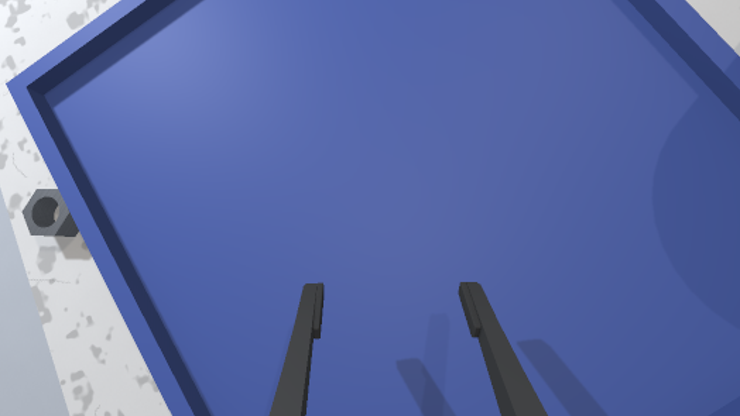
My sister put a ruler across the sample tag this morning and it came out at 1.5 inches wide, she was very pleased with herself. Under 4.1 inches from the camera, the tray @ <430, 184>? no
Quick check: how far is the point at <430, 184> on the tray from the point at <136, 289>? approx. 4.8 inches
